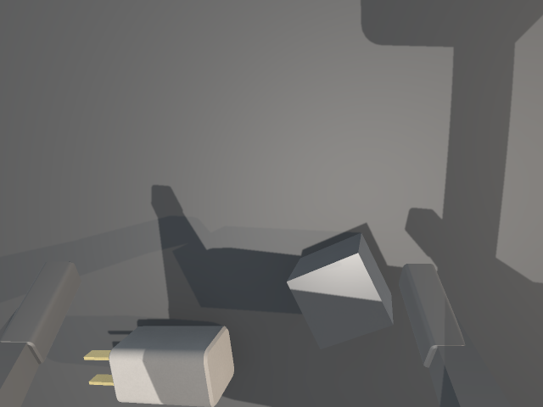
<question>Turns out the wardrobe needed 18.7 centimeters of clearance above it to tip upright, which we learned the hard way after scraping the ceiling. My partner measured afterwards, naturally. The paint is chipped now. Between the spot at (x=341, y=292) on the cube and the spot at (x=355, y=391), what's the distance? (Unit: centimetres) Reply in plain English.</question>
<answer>The distance from the spot at (x=341, y=292) on the cube to the spot at (x=355, y=391) is 6.6 centimeters.</answer>
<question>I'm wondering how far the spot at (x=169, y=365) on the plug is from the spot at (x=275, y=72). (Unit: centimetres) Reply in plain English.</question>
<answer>Taking depth into account, the spot at (x=169, y=365) on the plug and the spot at (x=275, y=72) are 13.1 centimeters apart.</answer>
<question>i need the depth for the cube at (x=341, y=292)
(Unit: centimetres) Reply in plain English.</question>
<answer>The cube at (x=341, y=292) sits 15.4 centimeters from the camera.</answer>
